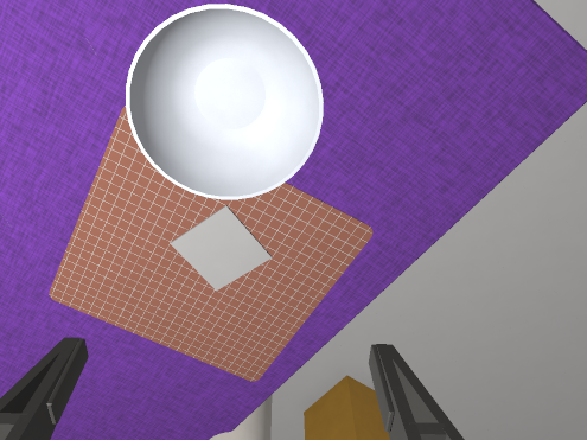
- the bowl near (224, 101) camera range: 39.2 cm
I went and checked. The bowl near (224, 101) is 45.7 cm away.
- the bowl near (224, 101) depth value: 45.7 cm
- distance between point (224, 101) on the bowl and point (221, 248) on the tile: 17.2 cm
